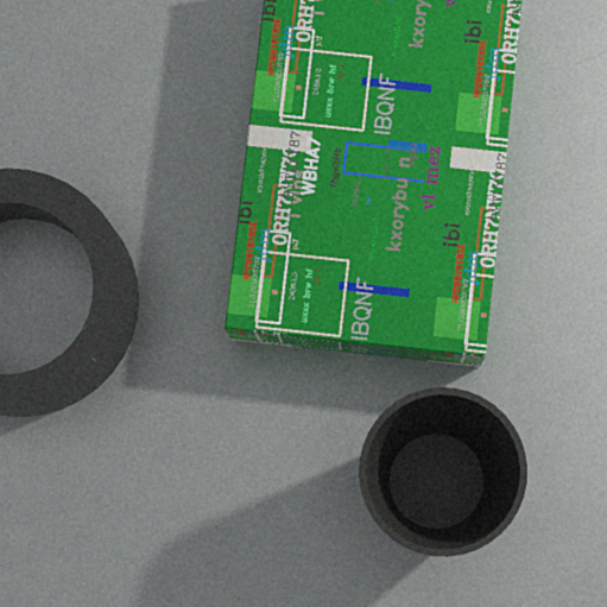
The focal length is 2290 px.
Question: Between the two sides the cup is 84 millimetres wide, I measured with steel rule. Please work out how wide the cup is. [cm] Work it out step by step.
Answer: True size ~ 8.4 cm (given)
No estimate is needed, so the answer is 8.4 cm.
